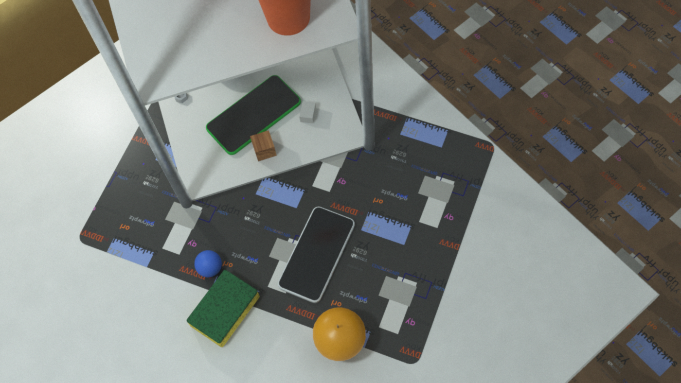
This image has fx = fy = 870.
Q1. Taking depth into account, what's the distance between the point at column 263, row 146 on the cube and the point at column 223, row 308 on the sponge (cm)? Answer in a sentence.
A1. I'd say 26cm.

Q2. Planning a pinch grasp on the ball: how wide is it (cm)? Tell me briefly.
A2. Looks like 4cm.

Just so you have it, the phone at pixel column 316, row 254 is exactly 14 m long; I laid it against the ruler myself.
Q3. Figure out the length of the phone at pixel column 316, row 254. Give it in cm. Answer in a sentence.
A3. 14 m can't be right. It looks like about 14cm.

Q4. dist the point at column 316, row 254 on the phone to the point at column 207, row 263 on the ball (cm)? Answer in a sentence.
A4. My estimate is 16cm.

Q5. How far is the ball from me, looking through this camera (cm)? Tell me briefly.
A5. 126cm from the camera.

